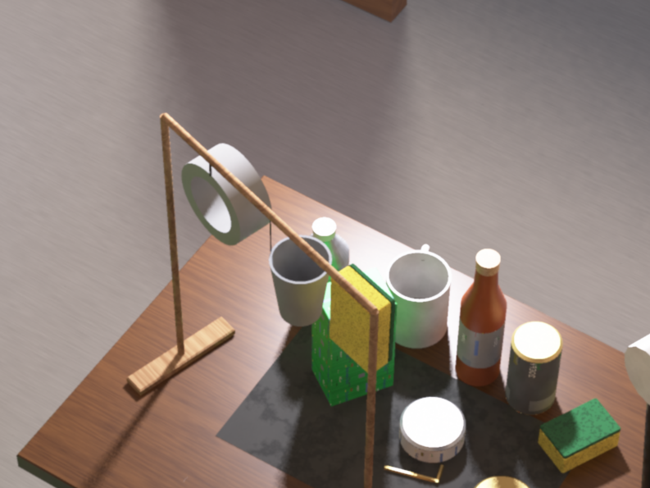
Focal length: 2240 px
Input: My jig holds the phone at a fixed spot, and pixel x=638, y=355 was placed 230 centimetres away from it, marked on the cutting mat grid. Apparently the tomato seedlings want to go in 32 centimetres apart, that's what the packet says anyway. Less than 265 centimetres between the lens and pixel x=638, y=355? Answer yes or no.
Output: yes
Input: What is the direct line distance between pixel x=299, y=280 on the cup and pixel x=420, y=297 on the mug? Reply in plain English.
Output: I get 45 centimetres.
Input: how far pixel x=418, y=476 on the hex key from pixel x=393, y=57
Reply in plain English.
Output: It comes to 180 centimetres.
